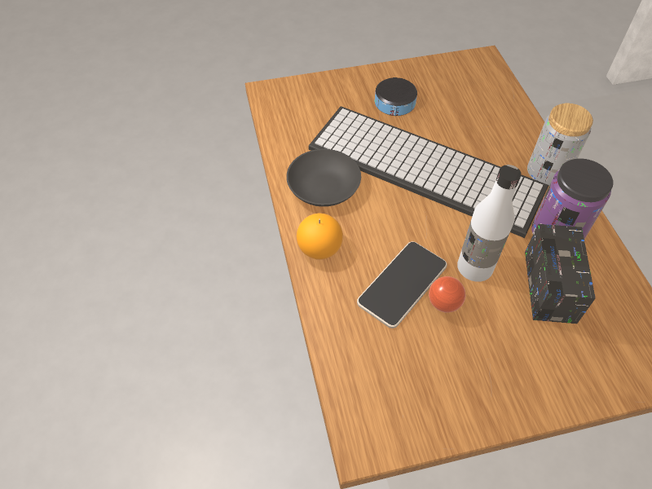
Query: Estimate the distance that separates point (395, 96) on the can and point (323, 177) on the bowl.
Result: 239 millimetres
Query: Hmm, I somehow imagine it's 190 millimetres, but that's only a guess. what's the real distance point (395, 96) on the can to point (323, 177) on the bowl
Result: 239 millimetres
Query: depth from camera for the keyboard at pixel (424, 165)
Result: 1115 millimetres
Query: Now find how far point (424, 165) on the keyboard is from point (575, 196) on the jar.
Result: 296 millimetres
